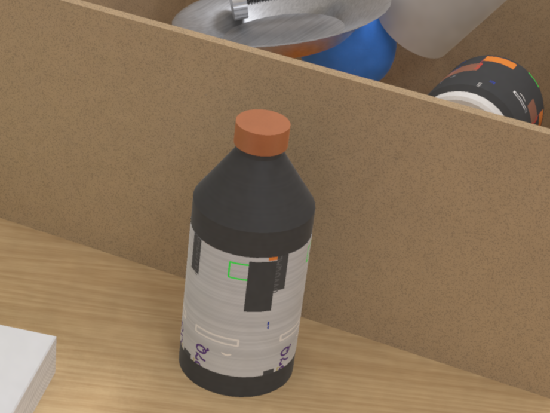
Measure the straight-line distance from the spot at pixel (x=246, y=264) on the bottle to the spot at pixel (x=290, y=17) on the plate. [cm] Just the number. 29.6
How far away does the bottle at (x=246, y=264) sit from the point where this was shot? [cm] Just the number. 80.1
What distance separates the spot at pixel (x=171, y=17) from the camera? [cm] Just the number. 117.9
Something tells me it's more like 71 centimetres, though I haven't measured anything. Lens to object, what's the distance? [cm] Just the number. 117.9
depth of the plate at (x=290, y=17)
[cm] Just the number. 104.4
